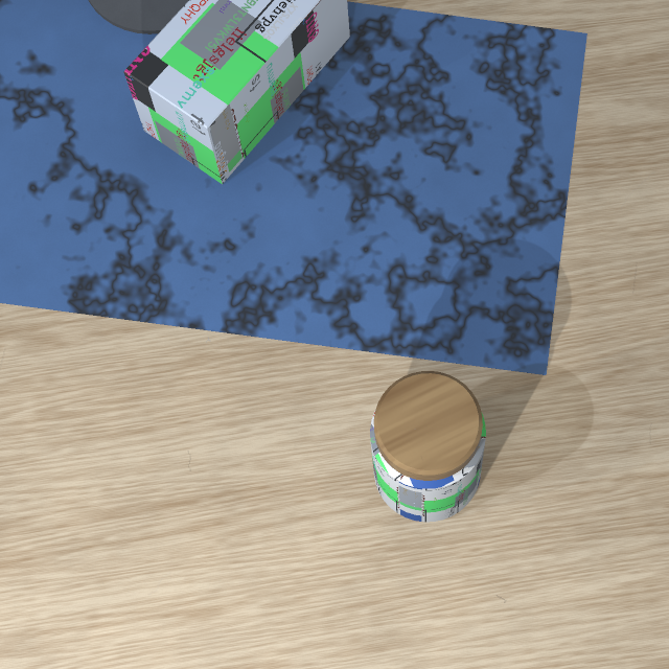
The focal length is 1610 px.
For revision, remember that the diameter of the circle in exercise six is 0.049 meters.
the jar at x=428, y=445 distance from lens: 0.811 meters
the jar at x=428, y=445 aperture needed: 0.057 meters
